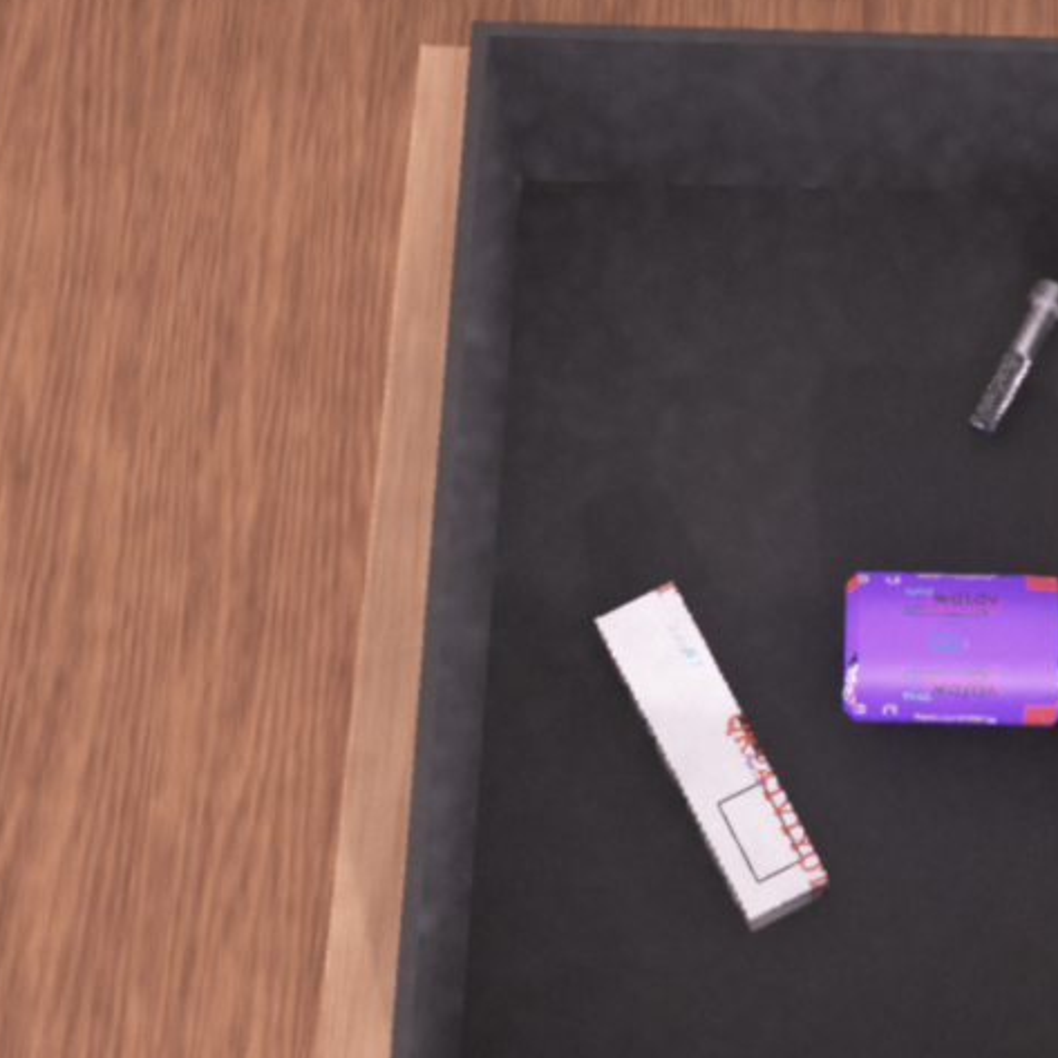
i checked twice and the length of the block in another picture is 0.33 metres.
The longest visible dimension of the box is 0.19 metres.
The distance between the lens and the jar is 1.33 metres.
